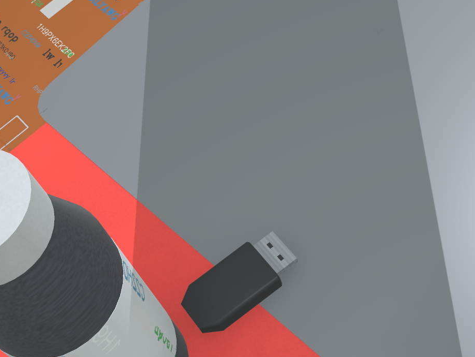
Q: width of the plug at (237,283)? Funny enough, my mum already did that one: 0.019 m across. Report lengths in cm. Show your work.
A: True span = 1.9 cm (given)
So the width is 1.9 cm.
